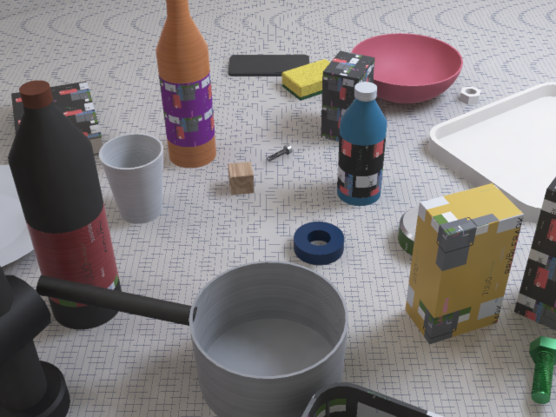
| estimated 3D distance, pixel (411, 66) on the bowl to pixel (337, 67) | 0.275 m. |
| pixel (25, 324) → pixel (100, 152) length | 0.356 m. |
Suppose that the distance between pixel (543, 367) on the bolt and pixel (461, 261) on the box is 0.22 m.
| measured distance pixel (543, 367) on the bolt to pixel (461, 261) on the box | 0.22 m. |
